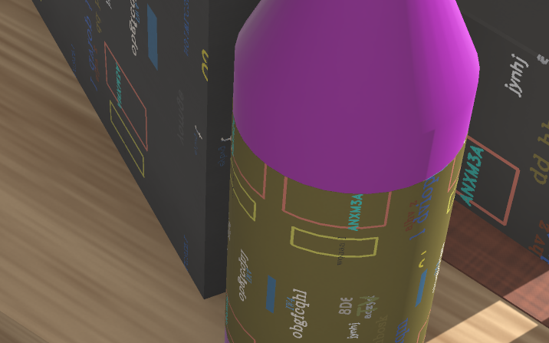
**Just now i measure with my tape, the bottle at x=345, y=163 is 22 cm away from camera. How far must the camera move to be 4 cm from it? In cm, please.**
That would be 18 cm.

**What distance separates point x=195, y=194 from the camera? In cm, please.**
Depth: 27.9 cm.

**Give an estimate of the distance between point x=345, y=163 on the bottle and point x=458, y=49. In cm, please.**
I get 2.6 cm.

